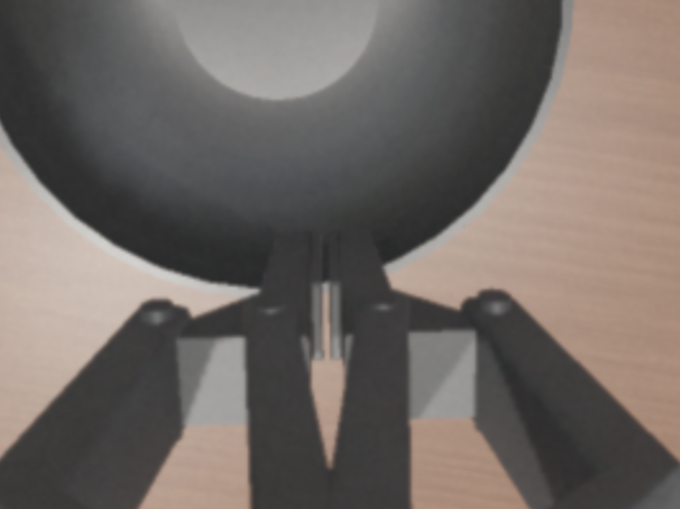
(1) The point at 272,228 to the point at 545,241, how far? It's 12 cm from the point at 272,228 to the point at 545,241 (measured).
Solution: 12 cm
